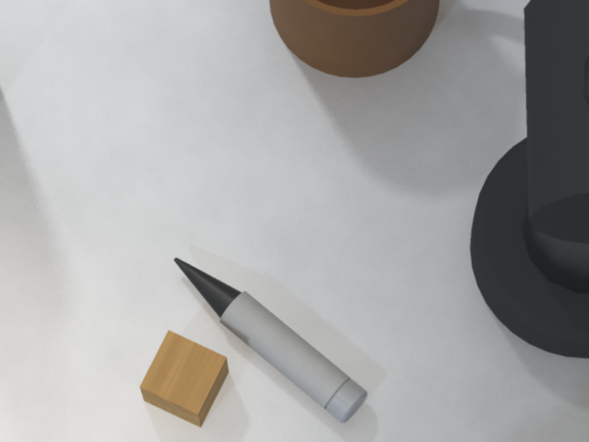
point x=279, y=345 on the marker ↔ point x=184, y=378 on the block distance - 1.8 in
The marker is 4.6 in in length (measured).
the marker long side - 4.6 in
